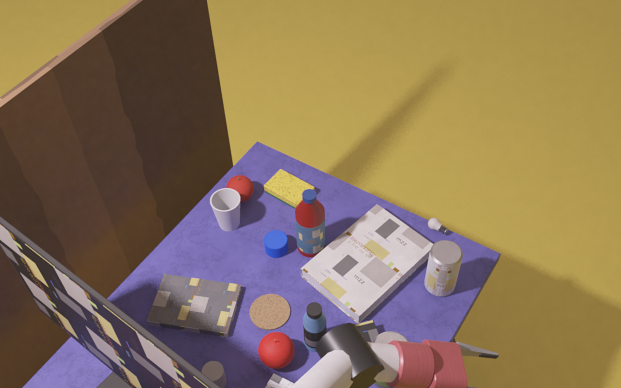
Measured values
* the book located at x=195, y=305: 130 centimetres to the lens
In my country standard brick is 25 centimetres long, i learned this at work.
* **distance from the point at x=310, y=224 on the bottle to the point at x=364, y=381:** 43 centimetres.
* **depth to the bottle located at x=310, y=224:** 130 centimetres.
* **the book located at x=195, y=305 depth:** 130 centimetres.
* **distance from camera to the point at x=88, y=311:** 97 centimetres.
